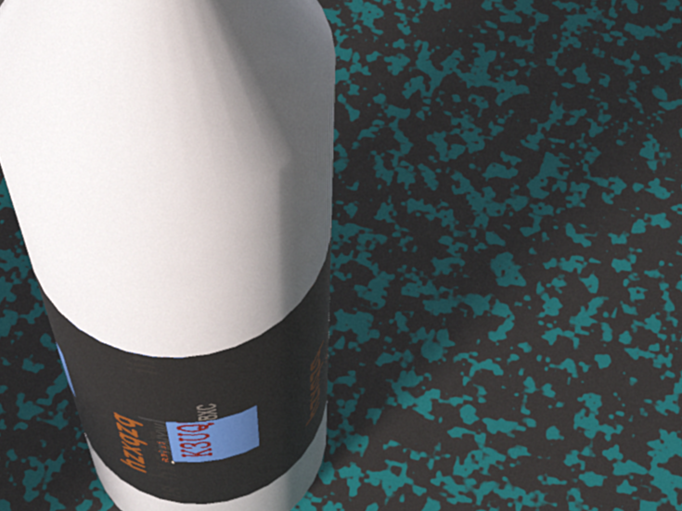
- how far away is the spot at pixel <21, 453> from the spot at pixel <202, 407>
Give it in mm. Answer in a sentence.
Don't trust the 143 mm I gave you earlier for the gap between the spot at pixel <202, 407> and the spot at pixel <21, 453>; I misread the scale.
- A string stretched from the spot at pixel <202, 407> to the spot at pixel <21, 453> would measure 146 mm.
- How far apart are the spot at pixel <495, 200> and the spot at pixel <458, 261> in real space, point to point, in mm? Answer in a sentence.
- The vector from the spot at pixel <495, 200> to the spot at pixel <458, 261> has a length of 33 mm.
